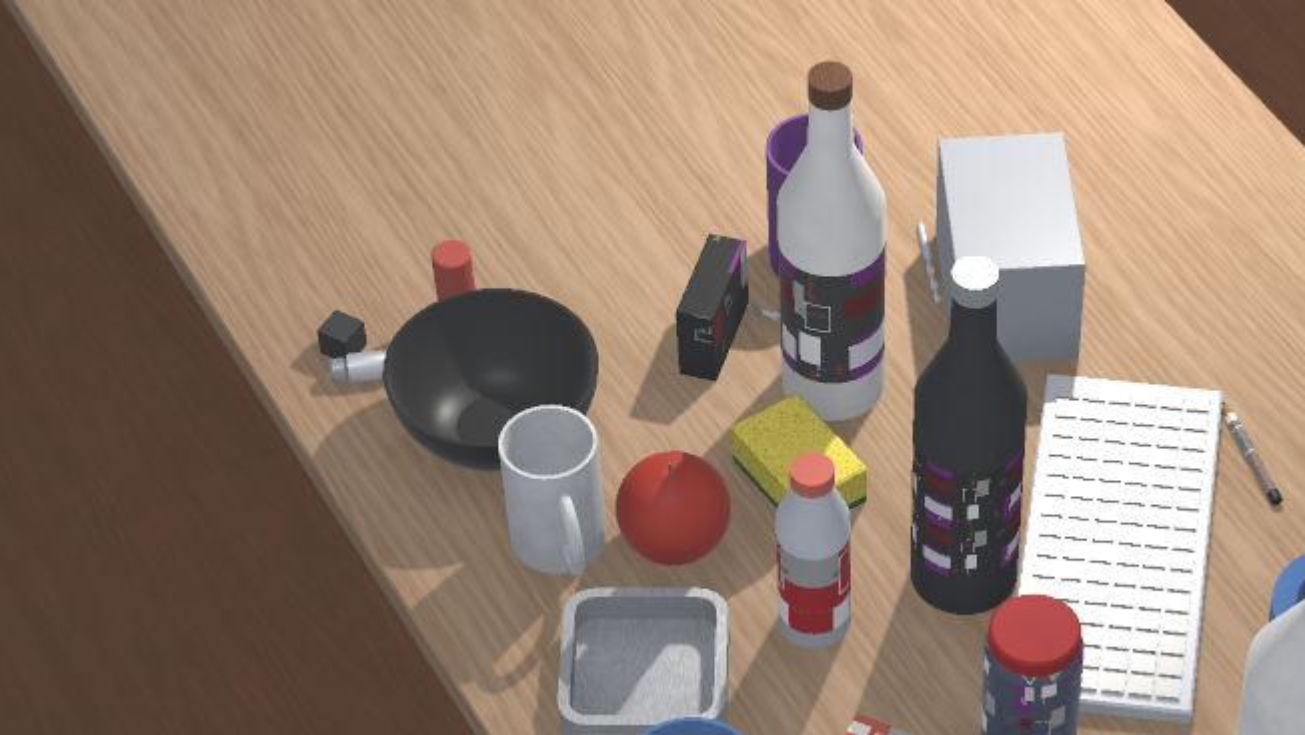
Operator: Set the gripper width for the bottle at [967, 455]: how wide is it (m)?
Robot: 0.07
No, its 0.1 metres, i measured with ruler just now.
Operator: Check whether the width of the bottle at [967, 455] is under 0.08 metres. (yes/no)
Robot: no
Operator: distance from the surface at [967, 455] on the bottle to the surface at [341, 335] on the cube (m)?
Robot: 0.73
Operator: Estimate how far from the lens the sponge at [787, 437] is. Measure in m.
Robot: 3.24
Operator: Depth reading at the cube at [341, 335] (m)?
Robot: 3.35
